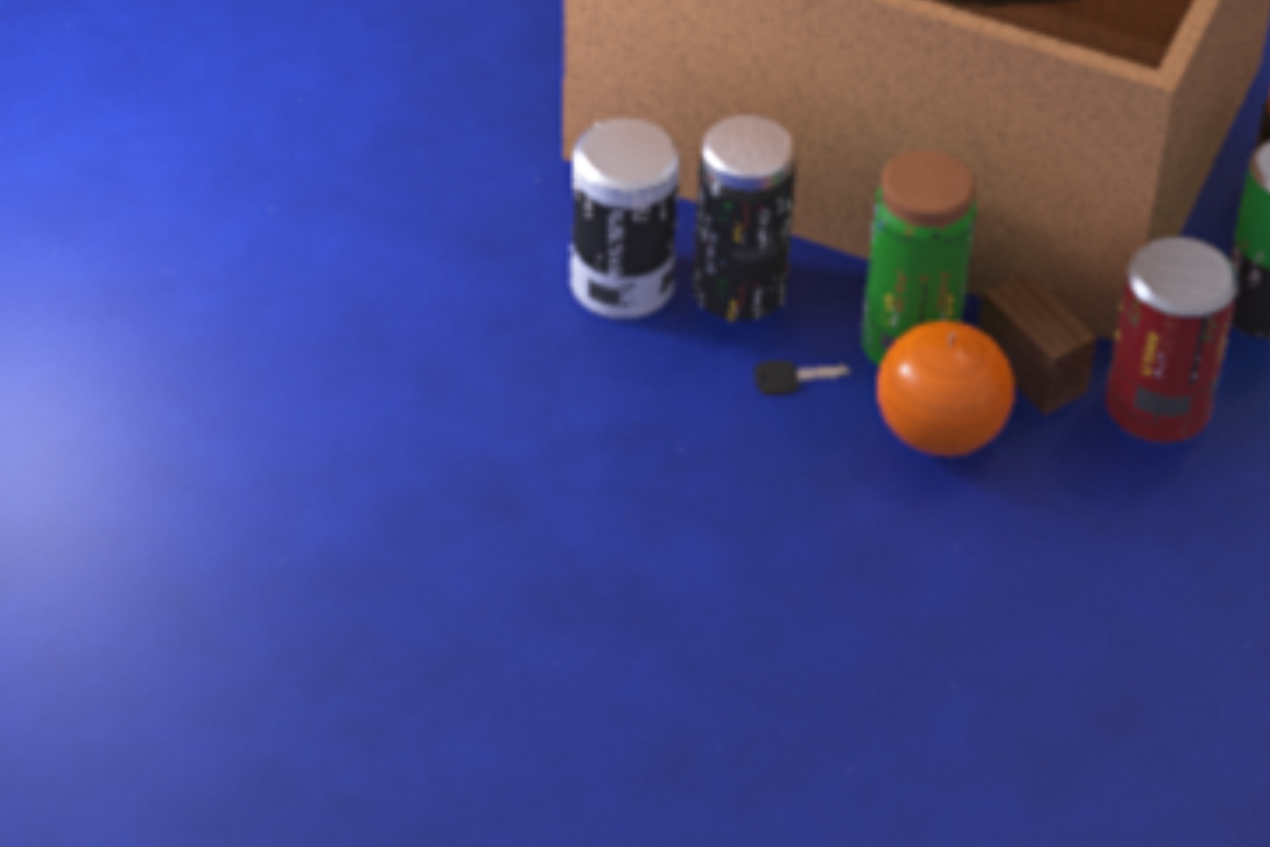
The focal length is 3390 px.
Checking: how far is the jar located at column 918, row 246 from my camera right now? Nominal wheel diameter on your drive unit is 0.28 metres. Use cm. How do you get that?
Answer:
Actual size ≈ 11.2 cm
Edge pixels: (912, 327), (931, 153)
Size in pixels = √((931 - 912)² + (327 - 153)²) = 175 px
Distance = focal length · actual size / size in pixels = 3390 · 11.2 / 175 = 217.0 cm
